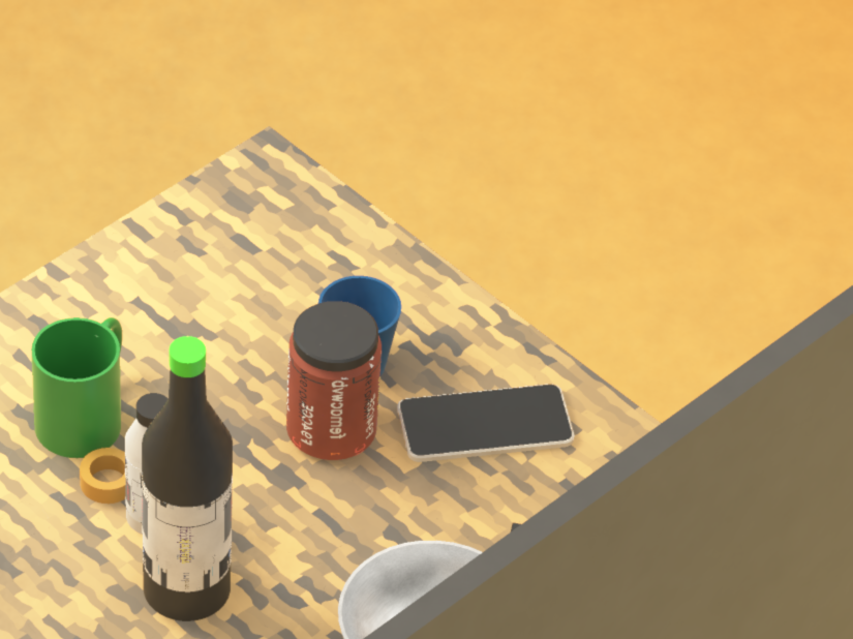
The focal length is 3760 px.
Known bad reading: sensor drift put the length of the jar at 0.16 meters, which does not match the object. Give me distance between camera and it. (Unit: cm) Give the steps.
Actual span ≈ 14.6 cm
Edge pixels: (331, 459), (336, 301)
Span in pixels = sqrt((336 - 331)^2 + (459 - 301)^2) = 158 px
Distance from the camera = focal length * actual span / span in pixels = 3760 * 14.6 / 158 = 347.4 cm
